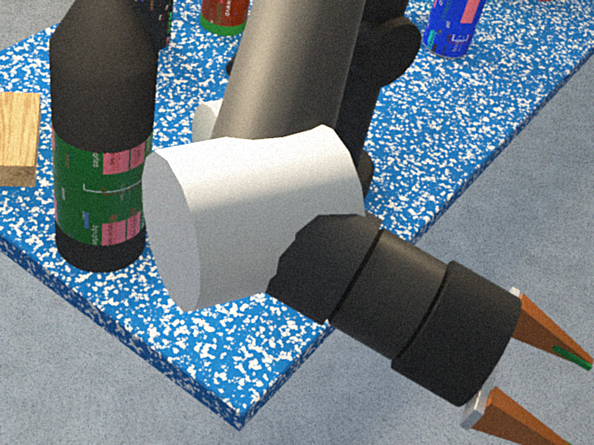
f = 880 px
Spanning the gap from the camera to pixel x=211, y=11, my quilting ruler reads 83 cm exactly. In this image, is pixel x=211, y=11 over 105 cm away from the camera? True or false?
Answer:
False
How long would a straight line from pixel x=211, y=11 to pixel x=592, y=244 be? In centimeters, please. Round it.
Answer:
99 cm
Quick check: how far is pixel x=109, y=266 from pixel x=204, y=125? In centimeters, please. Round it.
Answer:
12 cm
